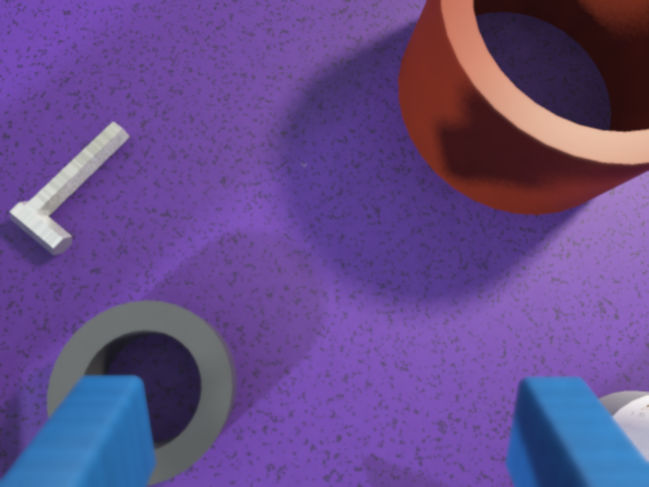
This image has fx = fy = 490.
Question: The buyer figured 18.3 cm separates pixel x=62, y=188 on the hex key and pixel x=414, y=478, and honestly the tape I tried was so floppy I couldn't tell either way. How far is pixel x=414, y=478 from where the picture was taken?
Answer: Roughly 15.2 cm from the viewpoint.

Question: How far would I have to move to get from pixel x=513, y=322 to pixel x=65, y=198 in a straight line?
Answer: Roughly 15.5 cm.

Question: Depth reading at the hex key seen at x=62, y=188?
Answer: I'd estimate 15.5 cm.

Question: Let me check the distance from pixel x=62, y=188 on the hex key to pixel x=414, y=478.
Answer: Approximately 14.4 cm.

